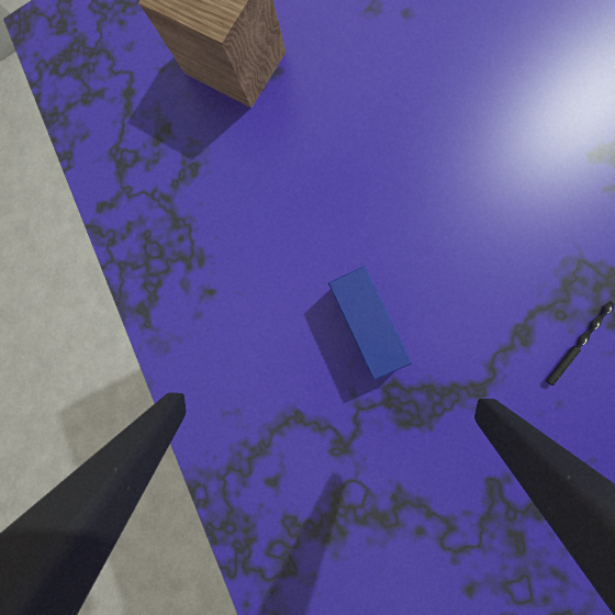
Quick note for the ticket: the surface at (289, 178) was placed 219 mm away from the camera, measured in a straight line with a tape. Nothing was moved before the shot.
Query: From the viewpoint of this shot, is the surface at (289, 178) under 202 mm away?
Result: no
